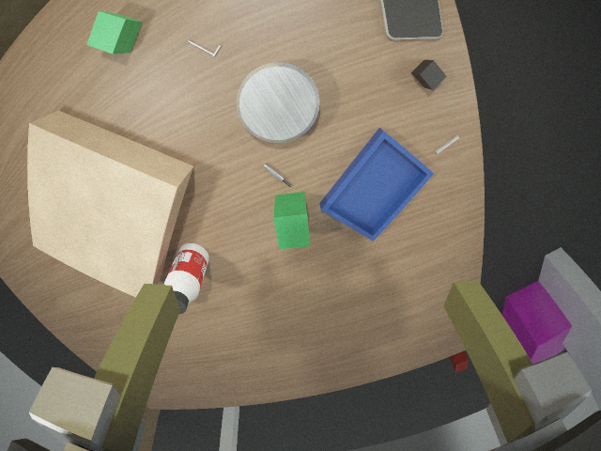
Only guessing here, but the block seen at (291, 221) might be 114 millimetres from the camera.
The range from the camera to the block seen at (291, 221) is 320 millimetres.
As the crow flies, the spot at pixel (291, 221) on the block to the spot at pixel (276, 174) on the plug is 63 millimetres.
